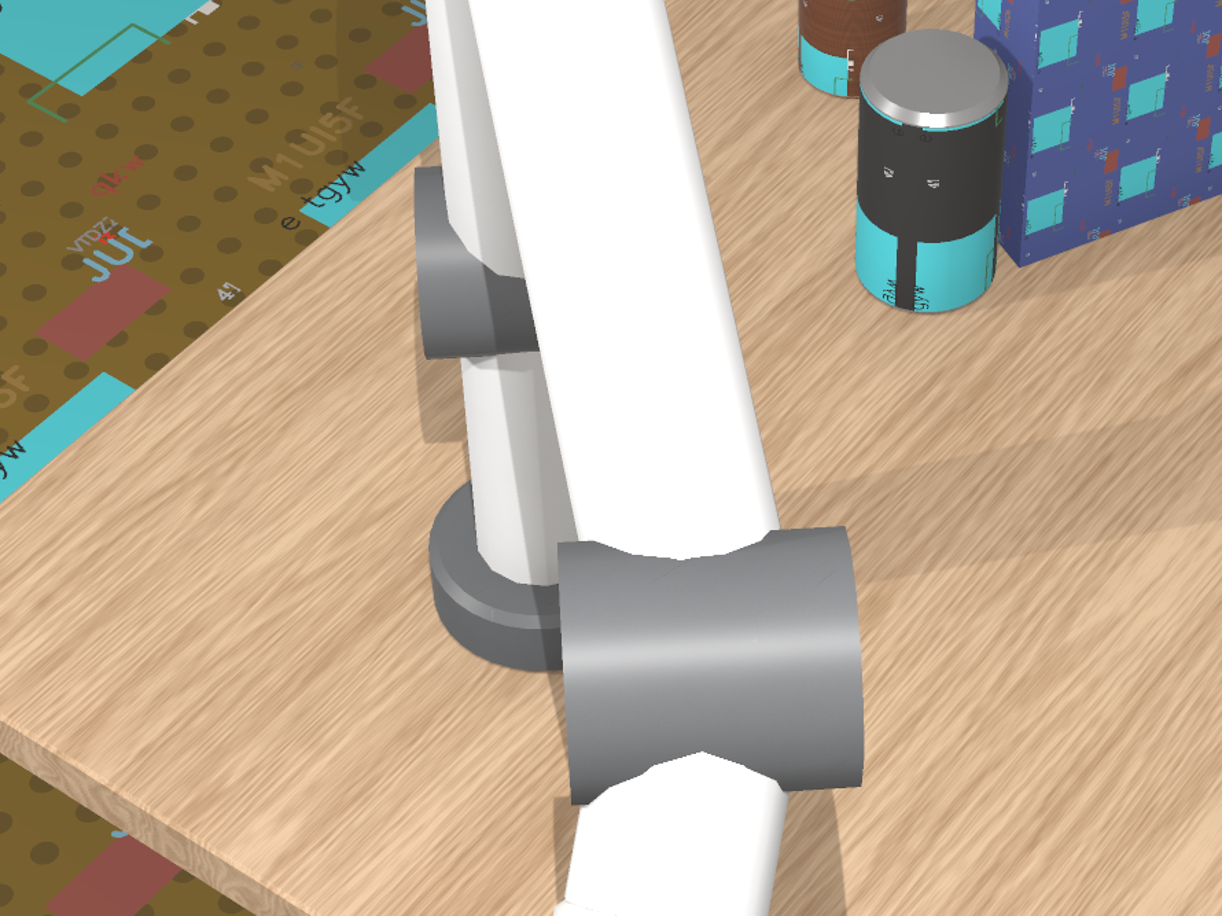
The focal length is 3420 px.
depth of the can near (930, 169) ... 151 cm
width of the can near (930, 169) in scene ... 6 cm
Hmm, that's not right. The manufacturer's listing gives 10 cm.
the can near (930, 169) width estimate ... 10 cm
